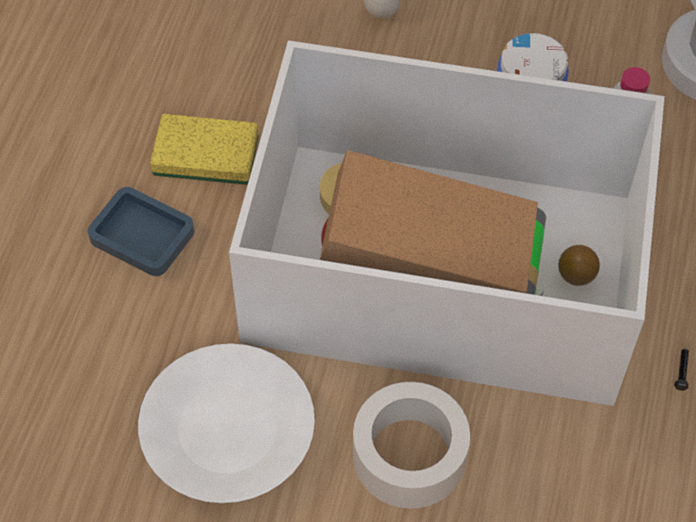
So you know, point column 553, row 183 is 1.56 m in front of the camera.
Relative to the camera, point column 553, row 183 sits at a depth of 1.56 m.
